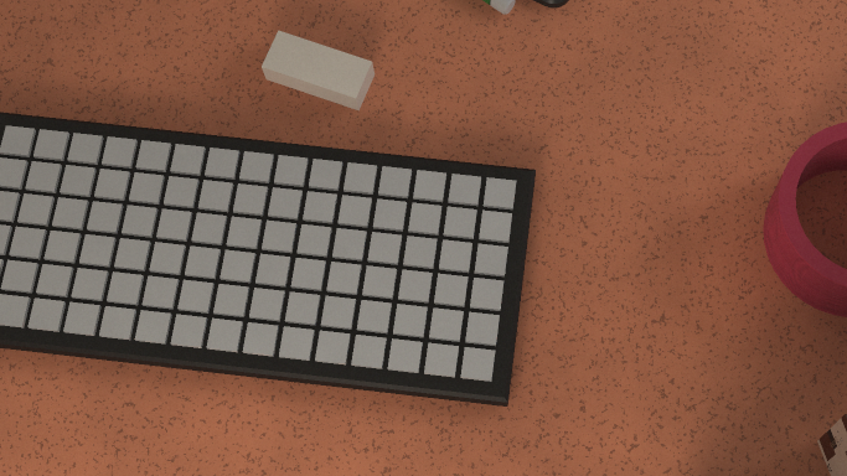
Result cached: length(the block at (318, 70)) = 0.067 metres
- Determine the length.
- 0.067 metres.
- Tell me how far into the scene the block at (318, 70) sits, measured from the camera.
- The depth is 0.893 metres.
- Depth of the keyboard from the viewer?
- The camera is 0.851 metres from the keyboard.
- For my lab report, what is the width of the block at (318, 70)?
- 0.031 metres wide.
